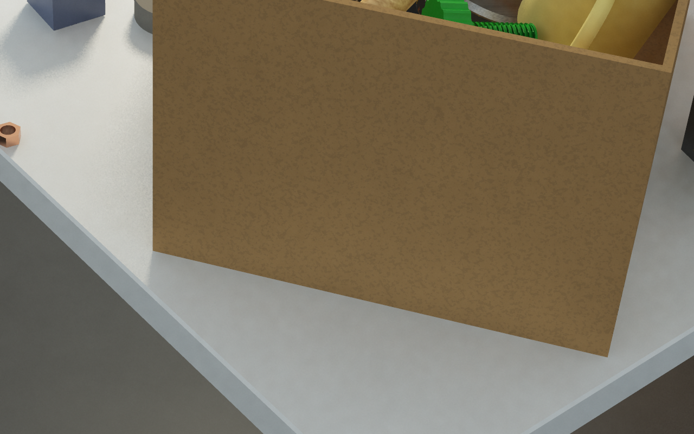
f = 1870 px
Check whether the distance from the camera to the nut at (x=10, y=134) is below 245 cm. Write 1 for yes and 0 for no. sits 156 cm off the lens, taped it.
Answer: 1
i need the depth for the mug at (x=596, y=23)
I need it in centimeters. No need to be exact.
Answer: 132
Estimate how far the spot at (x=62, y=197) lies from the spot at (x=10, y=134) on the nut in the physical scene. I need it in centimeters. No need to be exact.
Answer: 8
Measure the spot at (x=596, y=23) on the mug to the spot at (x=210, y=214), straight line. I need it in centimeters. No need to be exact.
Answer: 33
